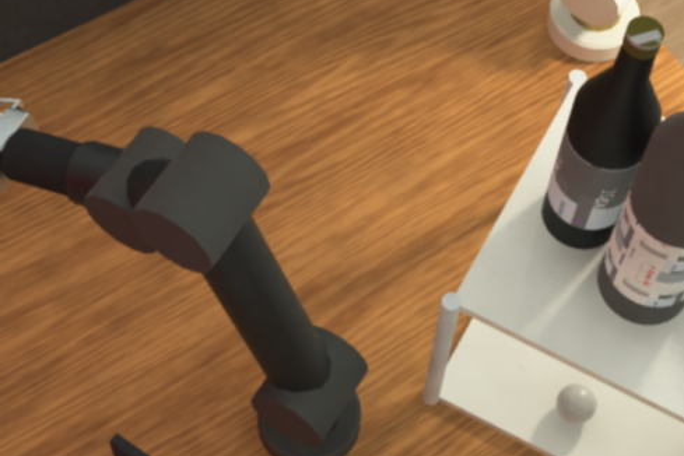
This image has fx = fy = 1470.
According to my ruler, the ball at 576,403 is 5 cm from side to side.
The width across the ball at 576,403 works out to 5 cm.
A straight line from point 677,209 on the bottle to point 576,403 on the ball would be 50 cm long.
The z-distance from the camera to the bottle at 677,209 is 146 cm.
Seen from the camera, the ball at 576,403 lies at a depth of 188 cm.
